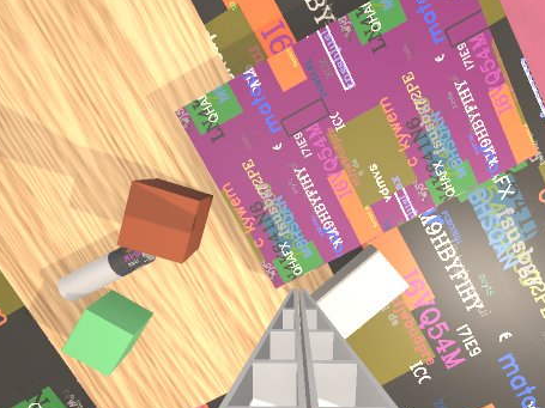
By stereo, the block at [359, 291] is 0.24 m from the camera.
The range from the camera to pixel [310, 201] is 0.234 m.
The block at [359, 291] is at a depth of 0.24 m.
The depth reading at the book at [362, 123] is 0.227 m.
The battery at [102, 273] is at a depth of 0.248 m.
